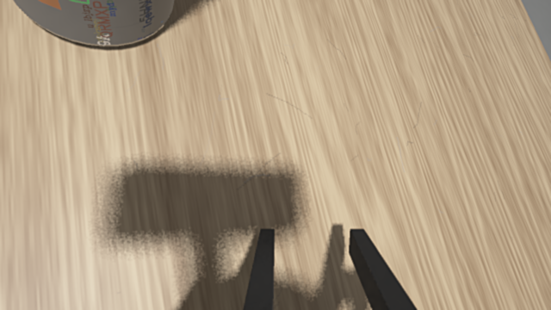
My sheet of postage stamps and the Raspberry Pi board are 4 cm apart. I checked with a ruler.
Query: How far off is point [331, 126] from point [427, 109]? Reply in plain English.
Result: A straight line from point [427, 109] to point [331, 126] would be 8.2 cm long.
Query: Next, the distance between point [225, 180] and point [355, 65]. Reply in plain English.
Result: Point [225, 180] and point [355, 65] are 11.4 cm apart.
